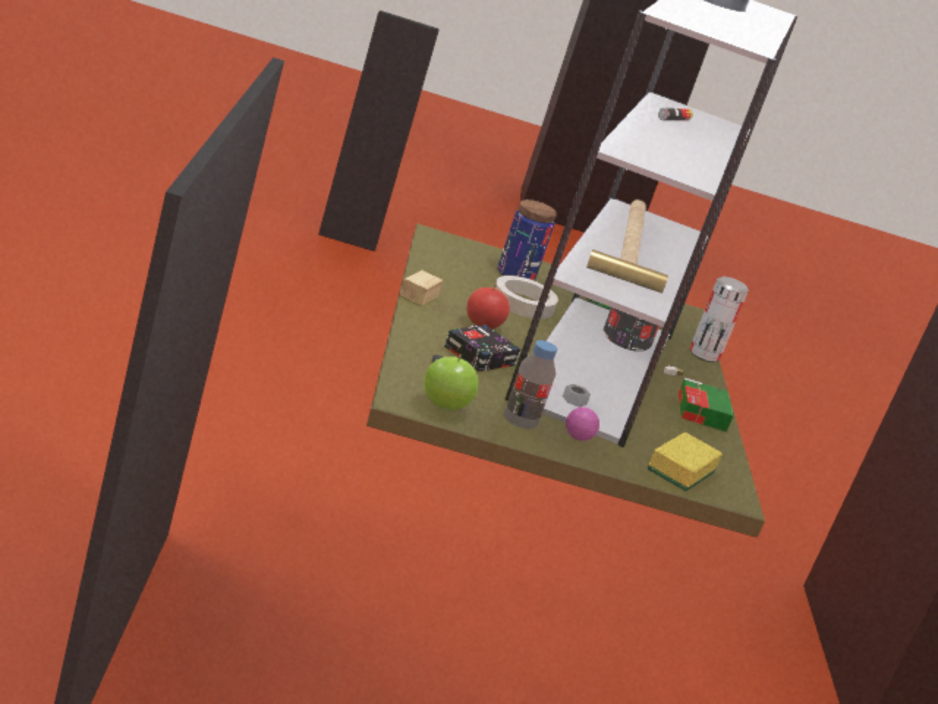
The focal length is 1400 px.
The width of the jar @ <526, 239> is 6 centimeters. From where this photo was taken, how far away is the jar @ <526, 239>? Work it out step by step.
Physical size = 6.0 cm (from the question)
Endpoints: (509, 234), (545, 247)
Apparent size = √((545 − 509)² + (247 − 234)²) = 38 px
Distance = focal length × physical size / apparent size = 1400 × 6.0 / 38 = 221.1 cm
